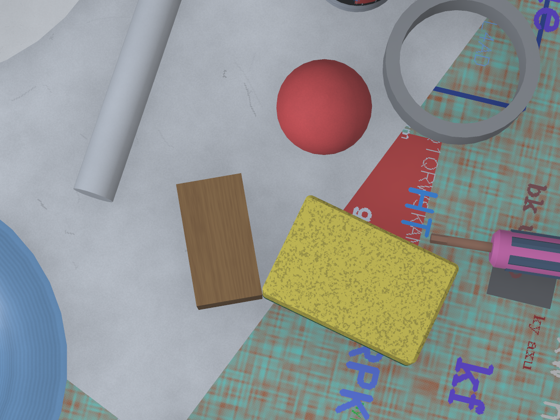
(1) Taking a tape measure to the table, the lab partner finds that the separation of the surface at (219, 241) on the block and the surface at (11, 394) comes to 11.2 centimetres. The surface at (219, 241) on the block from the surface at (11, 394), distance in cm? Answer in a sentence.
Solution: The segment joining the surface at (219, 241) on the block and the surface at (11, 394) has a length of 11.2 centimetres.
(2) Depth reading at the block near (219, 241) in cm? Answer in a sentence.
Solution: In camera coordinates, the block near (219, 241) has a depth of 67.7 centimetres.
